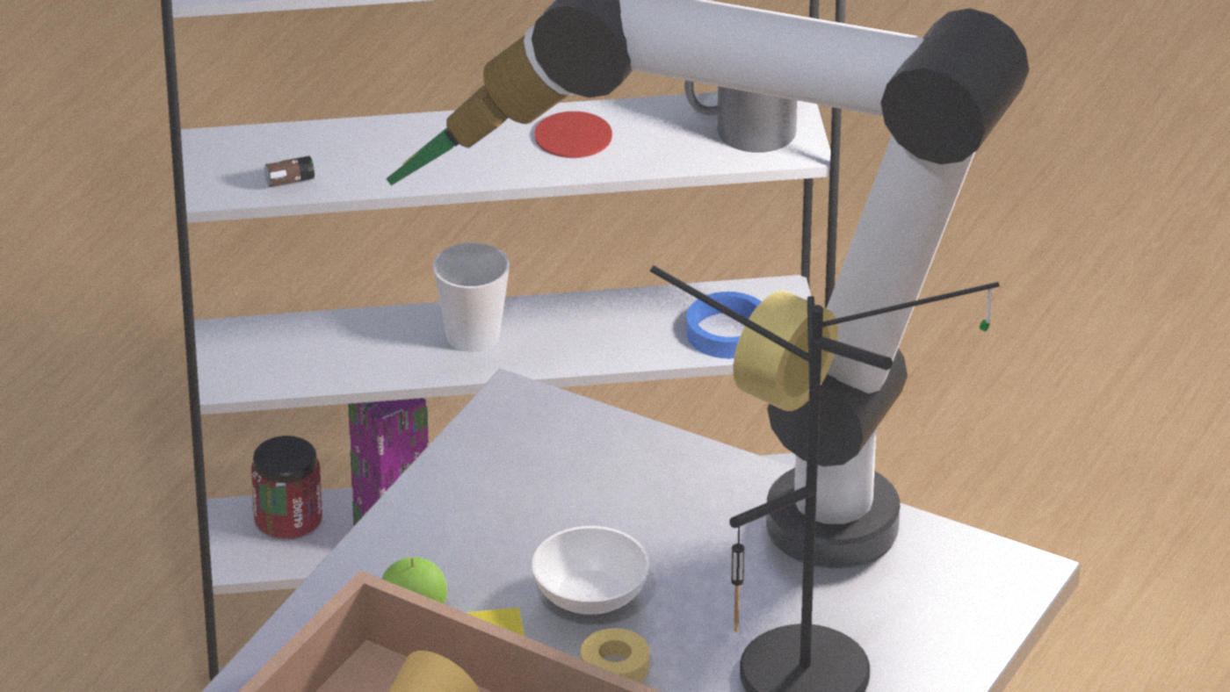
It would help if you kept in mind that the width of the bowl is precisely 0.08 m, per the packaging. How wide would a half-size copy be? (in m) Going by the figure you gave, it's 0.04 m.
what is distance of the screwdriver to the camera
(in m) The camera sees the screwdriver at a depth of 2.95 m.
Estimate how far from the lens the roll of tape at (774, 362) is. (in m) The roll of tape at (774, 362) sits 2.99 m from the camera.
